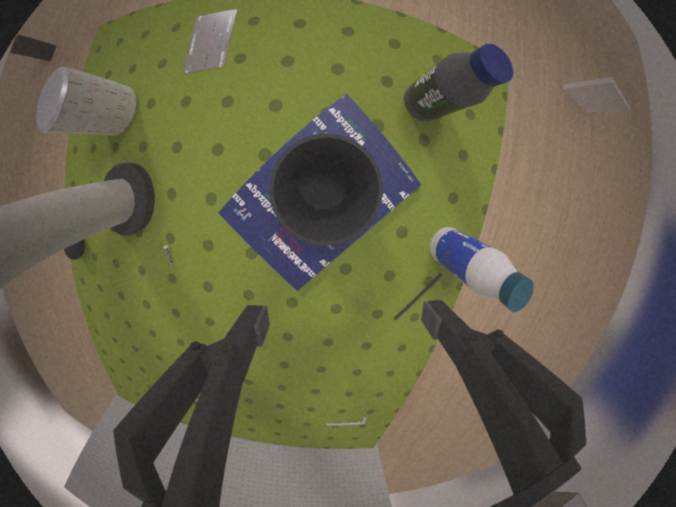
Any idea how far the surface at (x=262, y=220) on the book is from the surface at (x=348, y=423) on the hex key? Around 39 centimeters
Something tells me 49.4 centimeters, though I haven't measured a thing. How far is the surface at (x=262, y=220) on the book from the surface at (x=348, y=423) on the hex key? Around 39 centimeters
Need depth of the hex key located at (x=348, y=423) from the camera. Around 37.4 centimeters
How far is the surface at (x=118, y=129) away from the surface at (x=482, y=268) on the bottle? Around 41.7 centimeters
